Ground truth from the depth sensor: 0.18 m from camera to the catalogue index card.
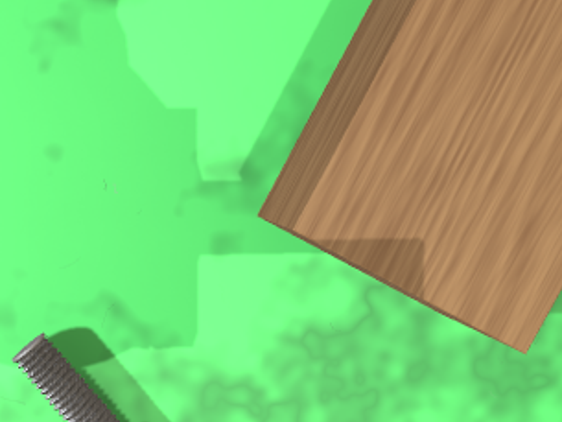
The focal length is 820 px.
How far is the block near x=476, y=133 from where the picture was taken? 0.16 m
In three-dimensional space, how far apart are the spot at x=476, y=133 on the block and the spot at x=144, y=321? 0.087 m
